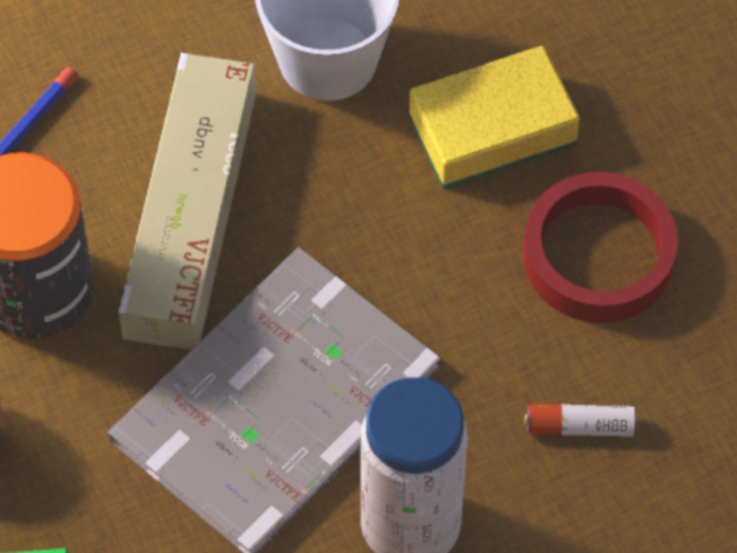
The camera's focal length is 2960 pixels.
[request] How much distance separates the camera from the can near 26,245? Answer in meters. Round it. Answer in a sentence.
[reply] The range from the camera to the can near 26,245 is 1.8 m.
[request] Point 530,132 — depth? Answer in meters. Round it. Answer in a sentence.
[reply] Measured from the camera, point 530,132 is 1.9 m away.
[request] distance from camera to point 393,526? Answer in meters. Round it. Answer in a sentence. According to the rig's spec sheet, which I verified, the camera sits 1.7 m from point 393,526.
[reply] Along the camera's viewing axis, point 393,526 is 1.7 m out.
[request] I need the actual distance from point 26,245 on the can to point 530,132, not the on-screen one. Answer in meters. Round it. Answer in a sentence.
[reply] Measured in 3D, the distance from point 26,245 on the can to point 530,132 is 0.3 m.
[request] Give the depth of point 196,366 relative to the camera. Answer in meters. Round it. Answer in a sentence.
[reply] The camera depth at point 196,366 is 1.8 m.
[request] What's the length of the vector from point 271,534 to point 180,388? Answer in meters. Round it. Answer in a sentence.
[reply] From point 271,534 to point 180,388 it is 0.1 m.
